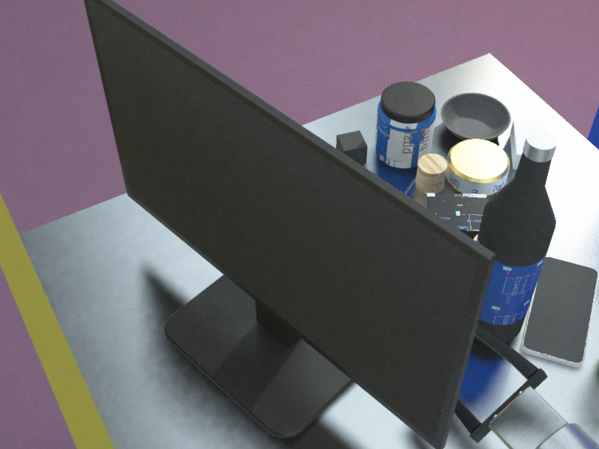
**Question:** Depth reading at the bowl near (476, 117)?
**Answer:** Approximately 1298mm.

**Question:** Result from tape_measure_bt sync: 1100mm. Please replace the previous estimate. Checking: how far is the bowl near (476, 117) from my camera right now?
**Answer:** 1100mm.

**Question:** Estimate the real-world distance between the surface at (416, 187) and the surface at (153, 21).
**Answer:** Approximately 1396mm.

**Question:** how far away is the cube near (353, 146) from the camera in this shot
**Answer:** Approximately 1029mm.

